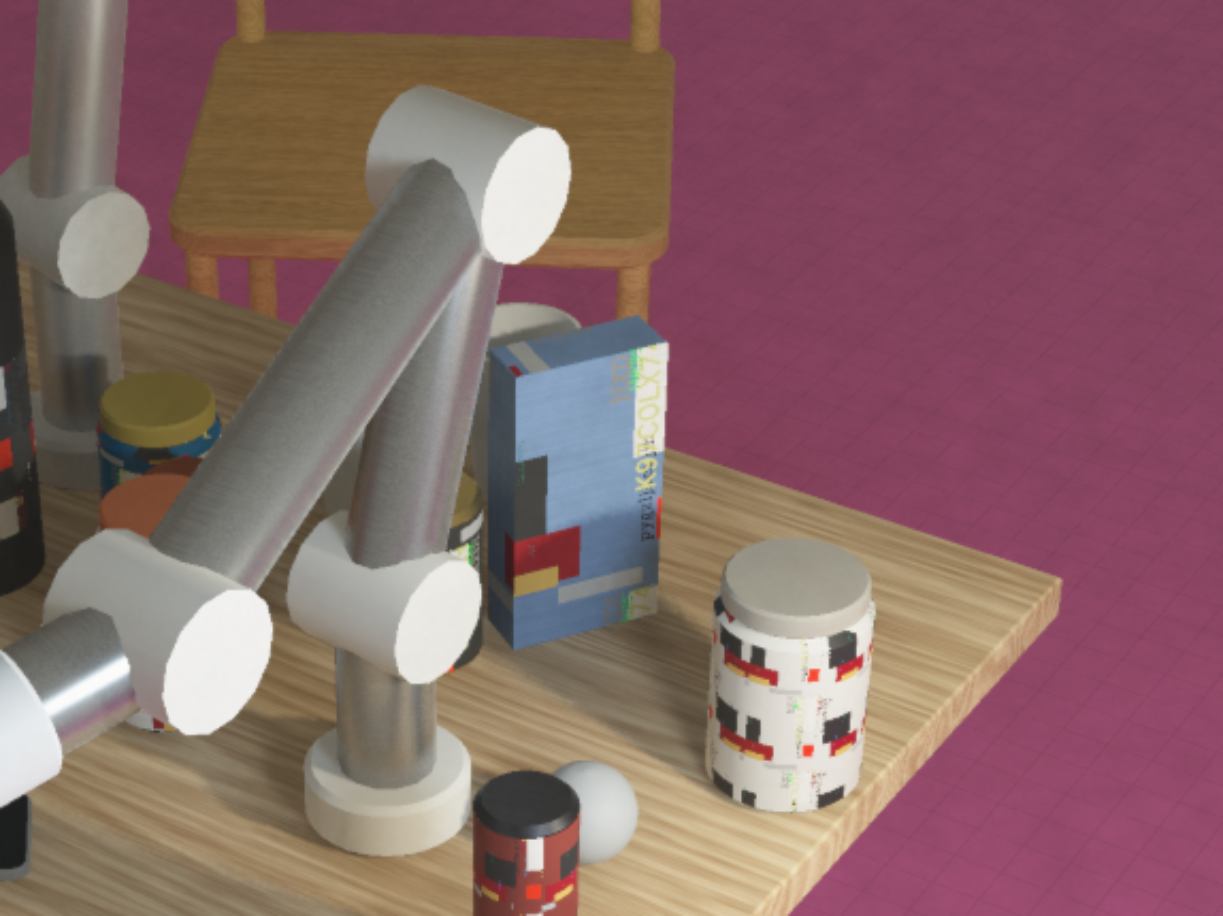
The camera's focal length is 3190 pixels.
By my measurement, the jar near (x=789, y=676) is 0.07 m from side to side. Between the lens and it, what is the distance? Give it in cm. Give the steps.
True span = 7.0 cm (given)
Edge pixels: (710, 668), (867, 682)
Span in the image = √((867 − 710)² + (682 − 668)²) = 158 px
Distance = focal length × true span / span in the image = 3190 × 7.0 / 158 = 141.3 cm
